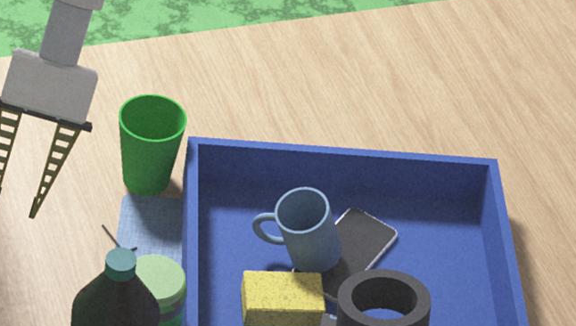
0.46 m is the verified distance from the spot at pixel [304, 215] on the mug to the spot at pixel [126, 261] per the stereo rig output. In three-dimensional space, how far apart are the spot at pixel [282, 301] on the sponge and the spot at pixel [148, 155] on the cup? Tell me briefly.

I get 0.25 m.

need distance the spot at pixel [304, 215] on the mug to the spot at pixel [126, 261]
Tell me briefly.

Straight line: 0.46 m.

